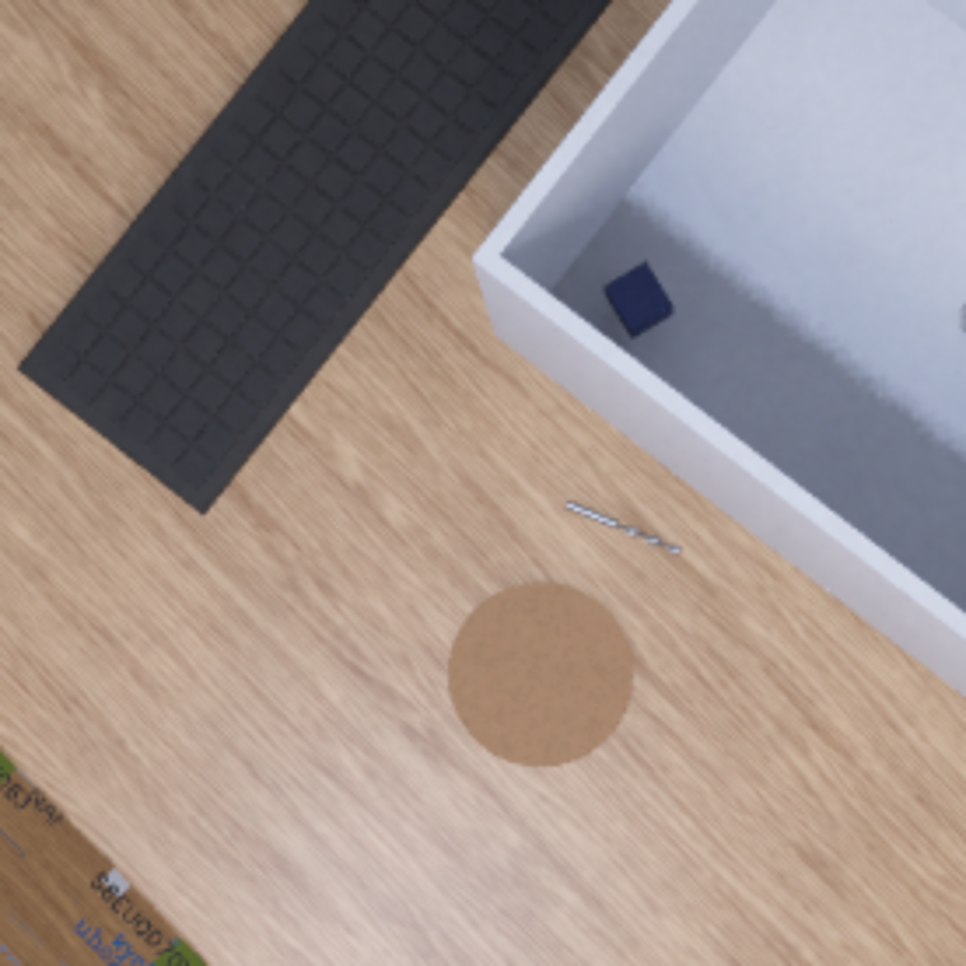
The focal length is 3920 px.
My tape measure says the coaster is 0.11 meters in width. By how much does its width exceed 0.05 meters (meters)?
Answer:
0.06 meters.
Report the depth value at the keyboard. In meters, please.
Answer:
2.37 meters.
